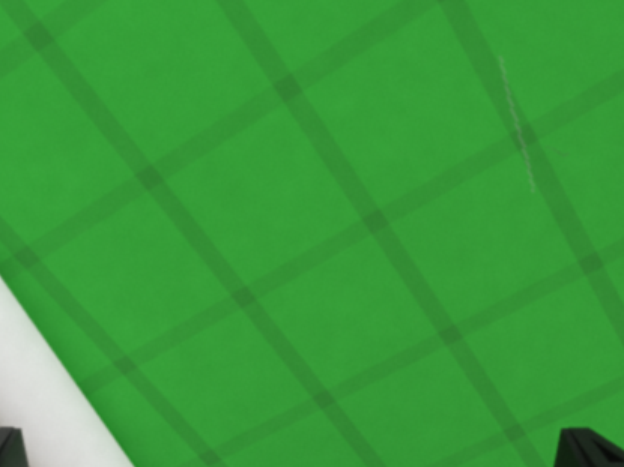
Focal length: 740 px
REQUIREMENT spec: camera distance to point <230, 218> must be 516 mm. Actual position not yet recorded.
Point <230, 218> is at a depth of 113 mm.
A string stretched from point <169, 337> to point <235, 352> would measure 11 mm.
